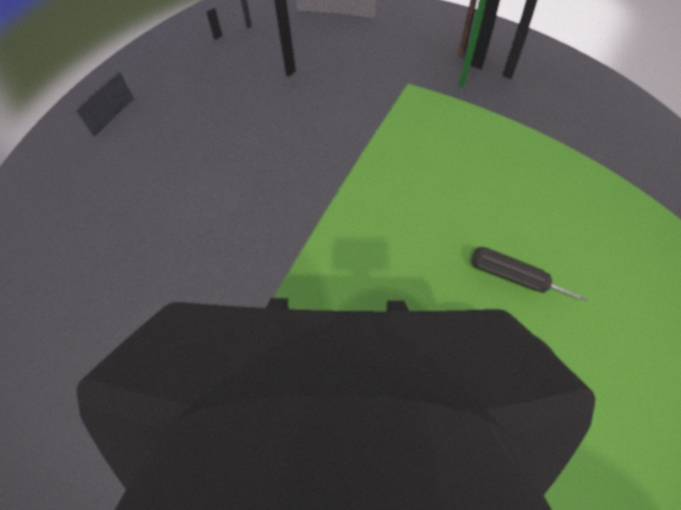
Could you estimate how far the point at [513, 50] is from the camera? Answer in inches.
65.1 in
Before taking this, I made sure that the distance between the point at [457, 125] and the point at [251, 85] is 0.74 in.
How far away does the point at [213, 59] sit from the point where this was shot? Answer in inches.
82.7 in
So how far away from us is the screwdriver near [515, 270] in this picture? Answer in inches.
8.7 in
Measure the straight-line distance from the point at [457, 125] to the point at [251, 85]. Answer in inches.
It looks closer to 76.9 in, so I'd double-check that 0.74 in.
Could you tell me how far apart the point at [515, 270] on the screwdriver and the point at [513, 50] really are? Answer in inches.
93.8 in
